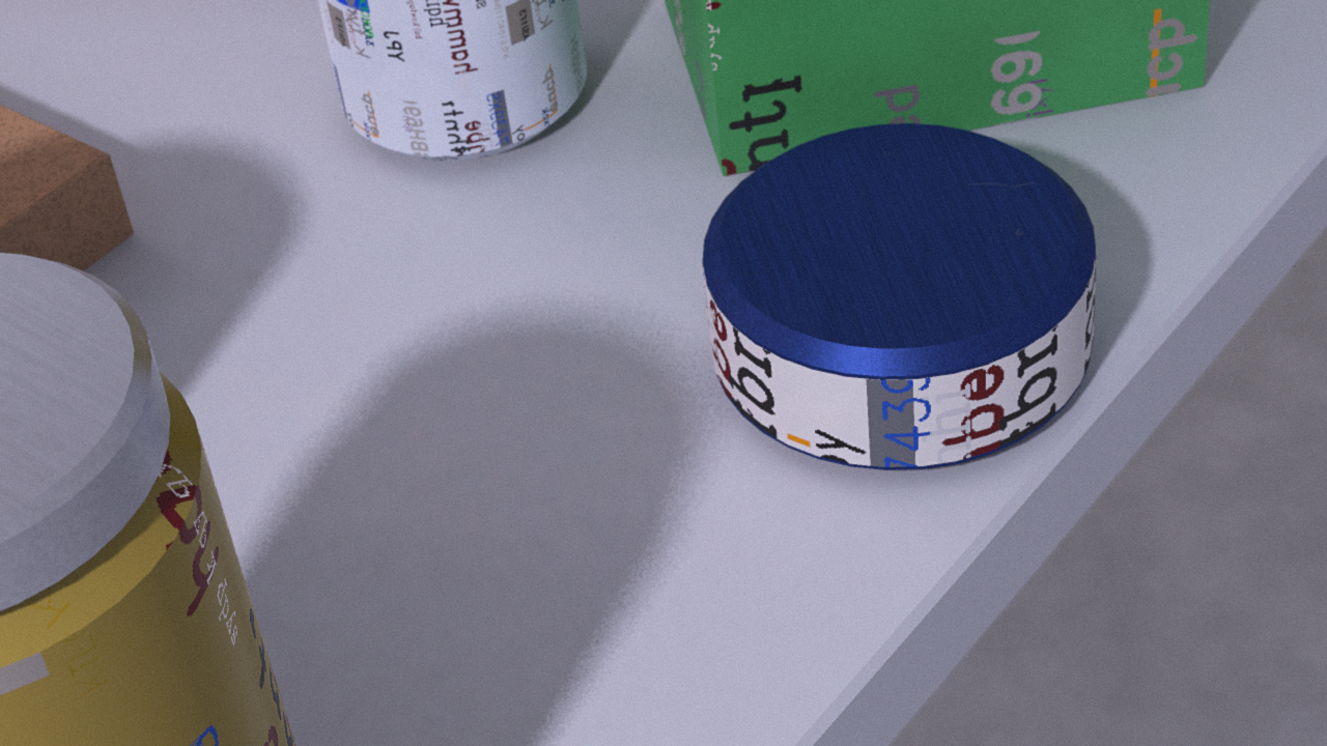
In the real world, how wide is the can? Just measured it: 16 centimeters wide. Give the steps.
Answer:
Actual size = 16.0 cm (given)
So the width is 16.0 cm.
